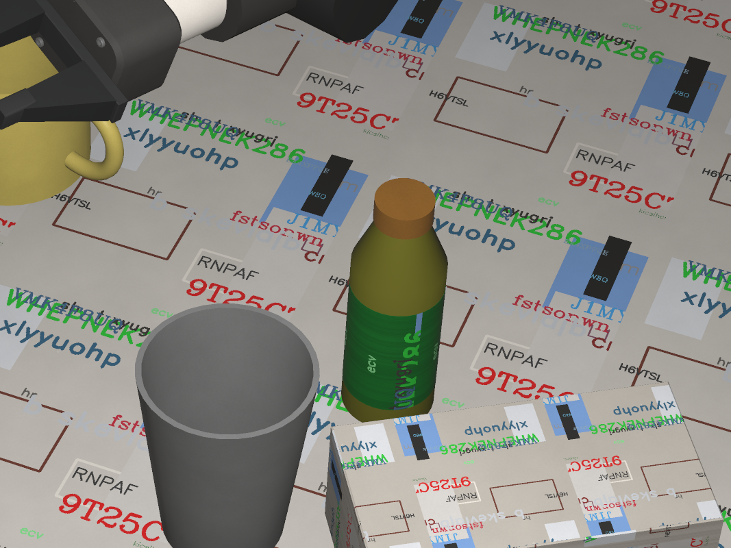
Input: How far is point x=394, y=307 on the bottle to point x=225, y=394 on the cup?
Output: Measured in 3D, the distance from point x=394, y=307 on the bottle to point x=225, y=394 on the cup is 9 centimeters.
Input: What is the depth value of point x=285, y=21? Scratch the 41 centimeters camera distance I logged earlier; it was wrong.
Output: Measured from the camera, point x=285, y=21 is 172 centimeters away.
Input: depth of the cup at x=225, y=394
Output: The camera is separated from the cup at x=225, y=394 by 143 centimeters.
